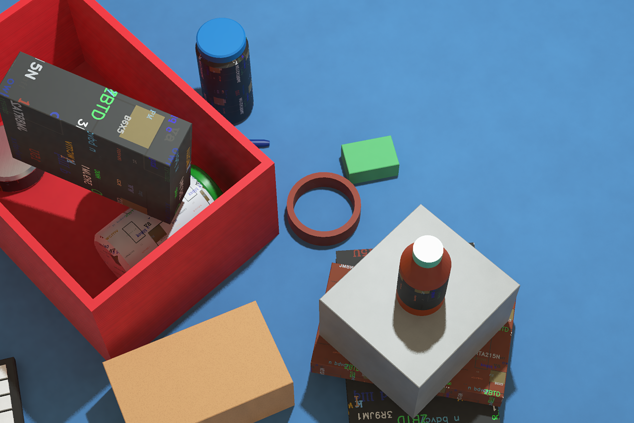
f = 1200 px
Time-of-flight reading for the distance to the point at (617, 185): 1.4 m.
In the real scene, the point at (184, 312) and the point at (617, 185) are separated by 0.5 m, point to point.
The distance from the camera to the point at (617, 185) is 1.4 m.
